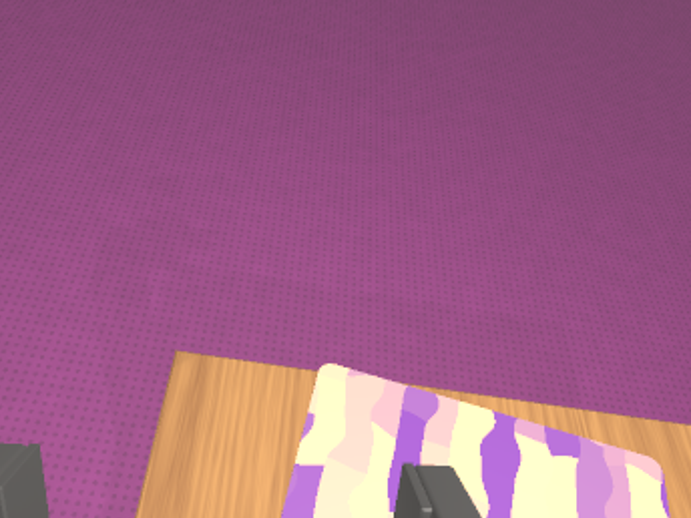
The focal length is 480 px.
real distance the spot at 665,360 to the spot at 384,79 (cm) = 160.2
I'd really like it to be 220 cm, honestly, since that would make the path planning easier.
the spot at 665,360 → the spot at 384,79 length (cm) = 160.2
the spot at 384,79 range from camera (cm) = 241.7
